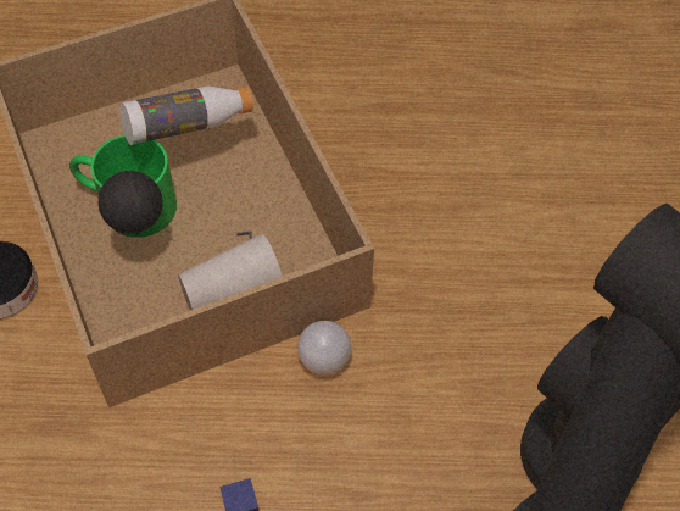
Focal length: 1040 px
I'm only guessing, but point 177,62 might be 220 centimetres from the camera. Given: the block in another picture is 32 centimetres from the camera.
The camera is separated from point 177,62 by 130 centimetres.
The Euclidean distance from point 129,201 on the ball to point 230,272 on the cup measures 13 centimetres.
